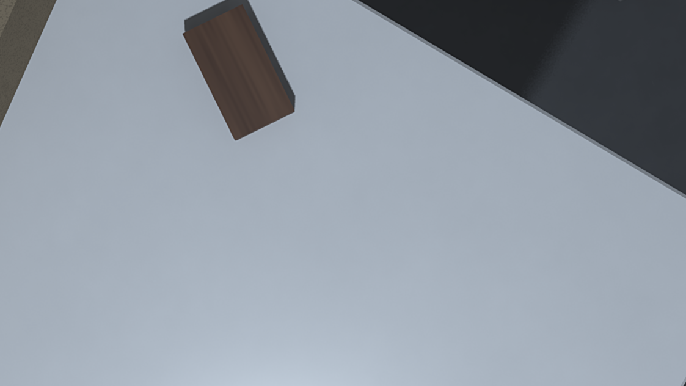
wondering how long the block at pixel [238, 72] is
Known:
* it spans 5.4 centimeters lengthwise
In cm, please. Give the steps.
Real span ≈ 5.4 cm (from the question)
There's nothing to calculate: the length is 5.4 cm.
